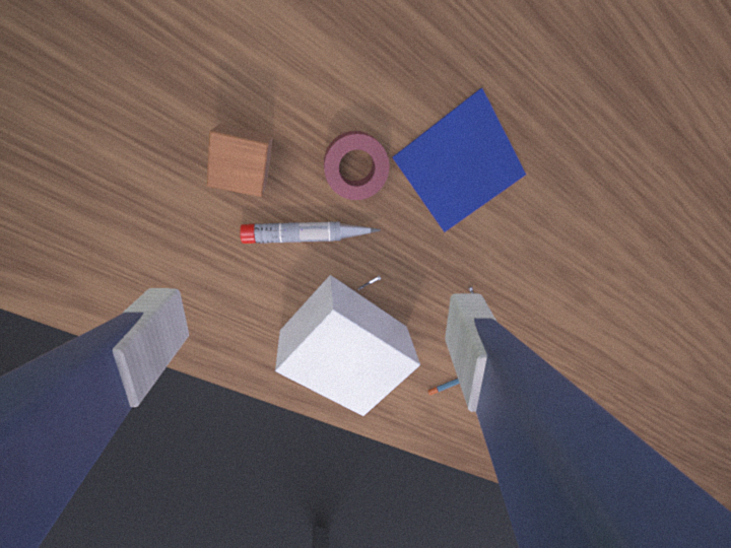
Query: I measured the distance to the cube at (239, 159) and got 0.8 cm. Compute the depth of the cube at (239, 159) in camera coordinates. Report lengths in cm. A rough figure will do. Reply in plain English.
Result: 0.8 cm can't be right. It looks like about 29 cm.
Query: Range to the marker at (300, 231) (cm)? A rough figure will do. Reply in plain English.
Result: Its depth is about 35 cm.
